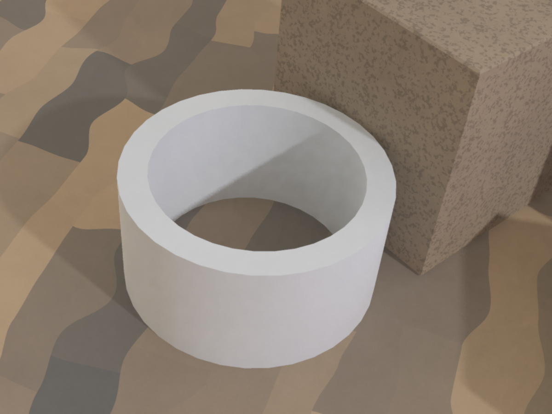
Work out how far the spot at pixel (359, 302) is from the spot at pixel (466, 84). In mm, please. 83
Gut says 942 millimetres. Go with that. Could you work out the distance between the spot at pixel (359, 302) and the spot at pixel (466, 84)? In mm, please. 83
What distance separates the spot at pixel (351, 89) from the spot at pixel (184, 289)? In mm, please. 100
